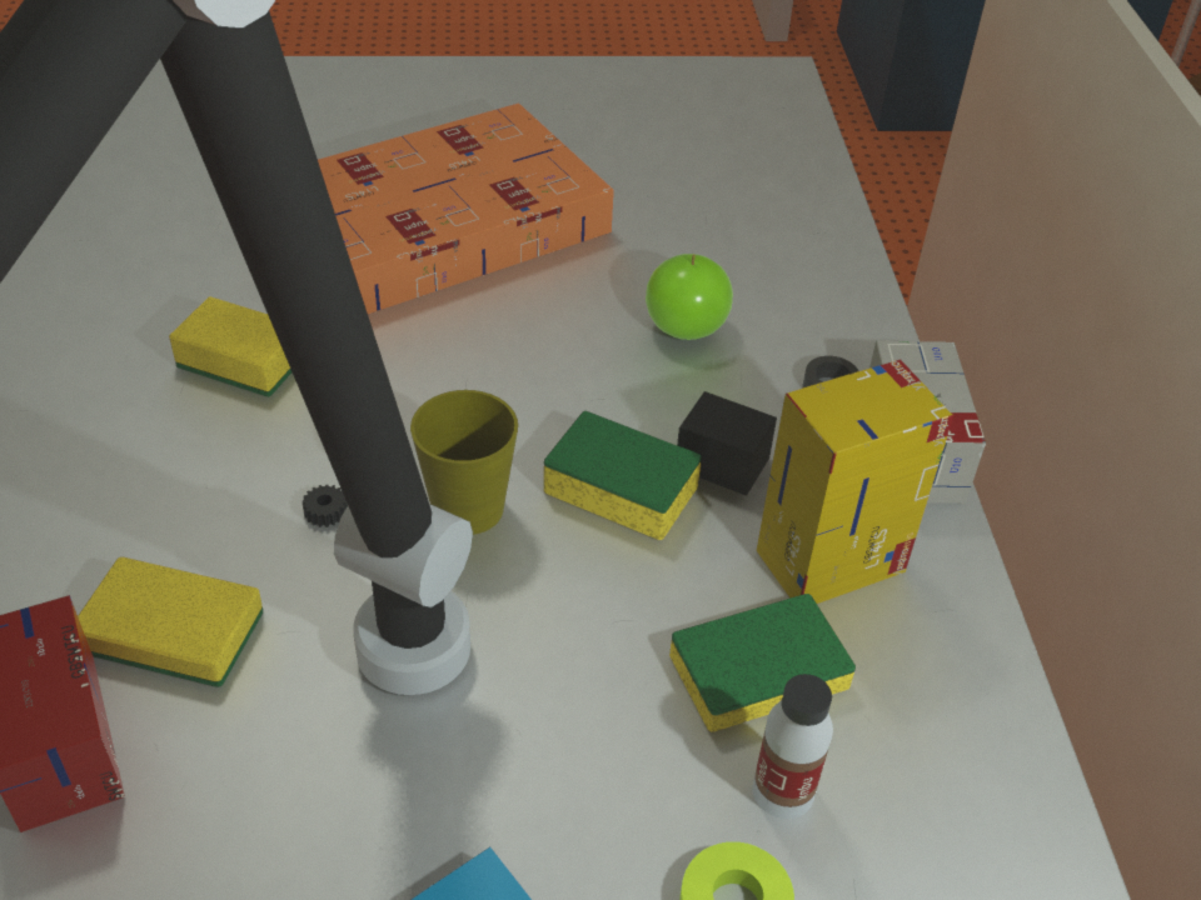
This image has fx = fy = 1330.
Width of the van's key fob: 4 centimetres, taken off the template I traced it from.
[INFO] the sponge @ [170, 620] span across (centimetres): 7.9
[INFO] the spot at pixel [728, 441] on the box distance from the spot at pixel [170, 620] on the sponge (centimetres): 45
